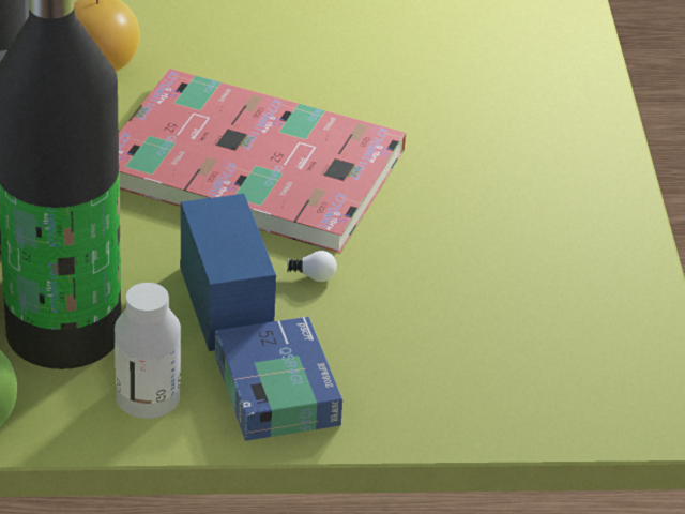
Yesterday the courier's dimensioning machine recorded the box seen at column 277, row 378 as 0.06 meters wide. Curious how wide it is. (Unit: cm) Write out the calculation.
Physical size = 6.0 cm (from the question)
There's nothing to calculate: the width is 6.0 cm.
